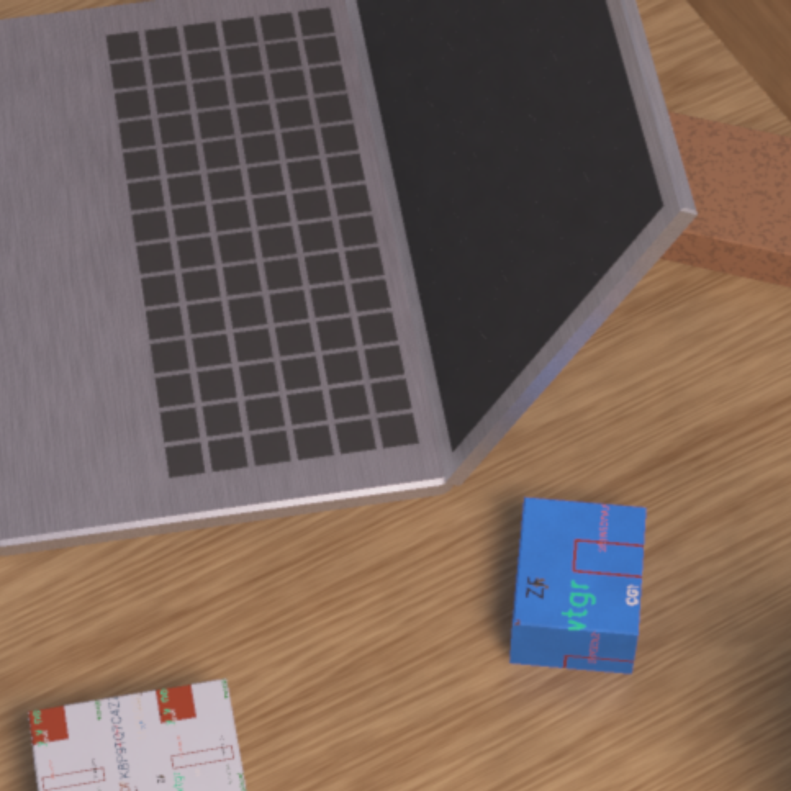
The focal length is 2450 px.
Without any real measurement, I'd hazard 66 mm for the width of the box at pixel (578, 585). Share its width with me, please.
About 52 mm across.
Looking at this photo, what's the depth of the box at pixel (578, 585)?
It's 1017 mm away.
